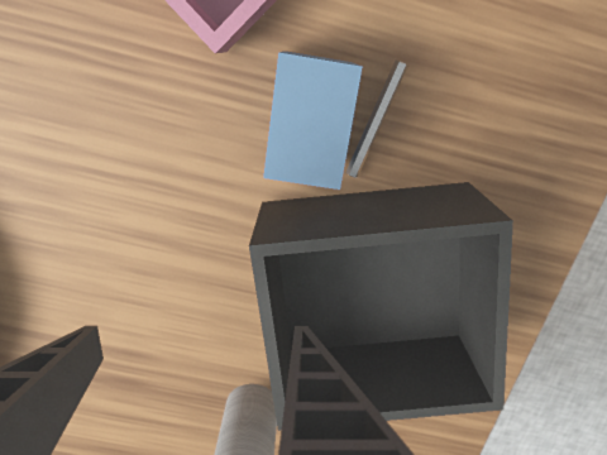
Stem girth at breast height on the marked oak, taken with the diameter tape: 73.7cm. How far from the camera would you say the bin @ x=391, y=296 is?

Approximately 27.6cm

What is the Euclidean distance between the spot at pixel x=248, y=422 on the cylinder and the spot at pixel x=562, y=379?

Approximately 101.2cm

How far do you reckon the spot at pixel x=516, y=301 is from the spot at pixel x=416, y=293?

Approximately 6cm

